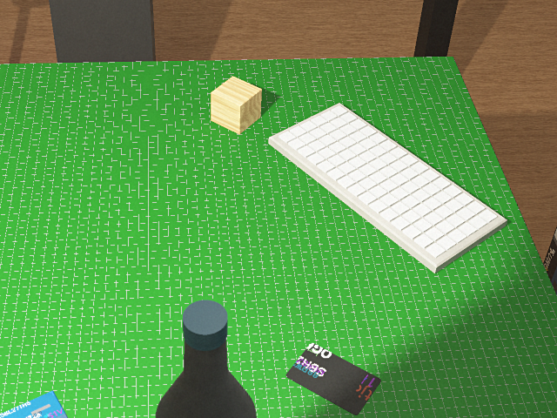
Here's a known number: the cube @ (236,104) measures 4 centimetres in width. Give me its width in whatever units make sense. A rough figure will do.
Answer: 4 centimetres wide.
